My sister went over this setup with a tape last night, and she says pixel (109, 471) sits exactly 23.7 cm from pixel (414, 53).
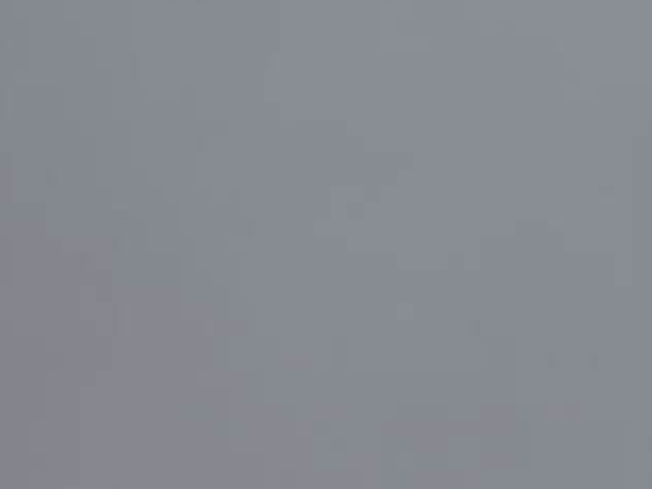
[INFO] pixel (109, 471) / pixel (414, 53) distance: 23.7 cm
